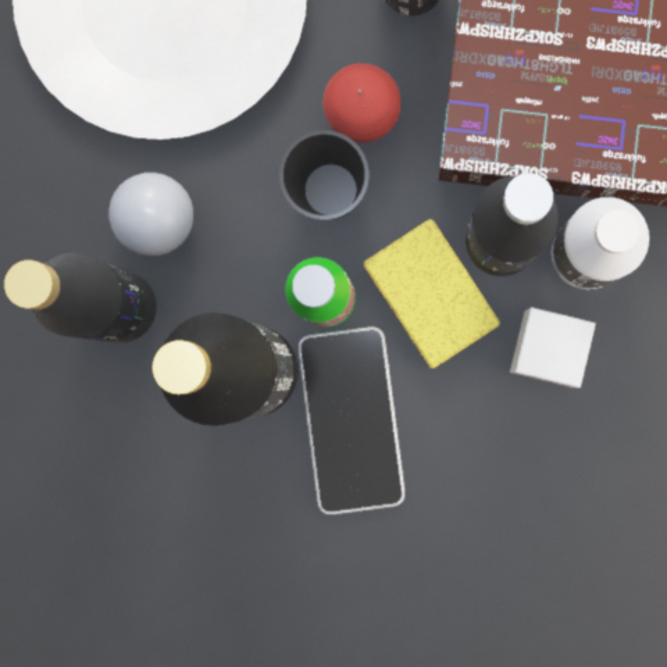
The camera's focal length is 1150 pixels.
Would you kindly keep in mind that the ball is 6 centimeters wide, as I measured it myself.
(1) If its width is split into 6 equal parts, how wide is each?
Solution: It works out to 1 centimeter.
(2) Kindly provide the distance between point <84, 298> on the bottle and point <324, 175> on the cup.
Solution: It comes to 24 centimeters.
